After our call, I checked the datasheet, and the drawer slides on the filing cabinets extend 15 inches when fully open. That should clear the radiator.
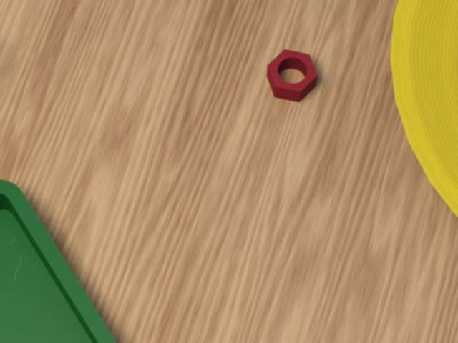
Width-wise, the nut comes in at 0.9 inches.
